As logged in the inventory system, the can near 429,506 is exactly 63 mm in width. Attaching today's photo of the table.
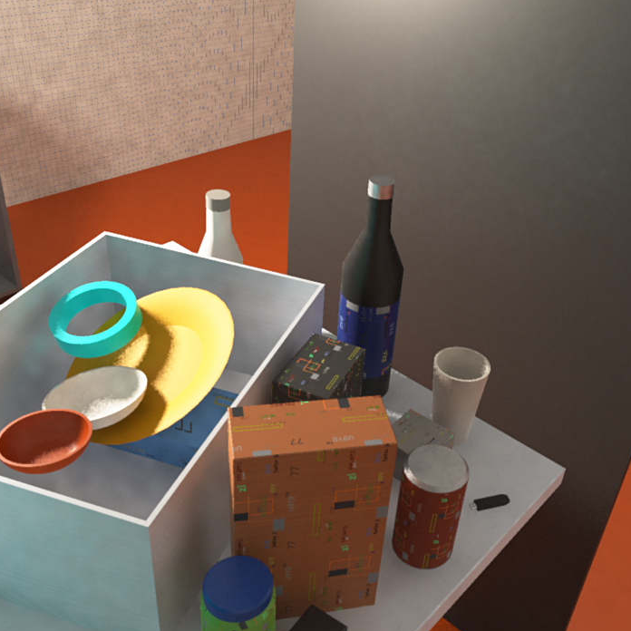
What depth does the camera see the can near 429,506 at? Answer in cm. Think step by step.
True span = 6.3 cm (given)
Opposite edges: (398, 501), (460, 512)
Span in pixels = √((460 − 398)² + (512 − 501)²) = 63 px
Focal length ≈ 750 px
Distance from the camera = focal length × true span ÷ span in pixels = 750 × 6.3 ÷ 63 = 75.0 cm
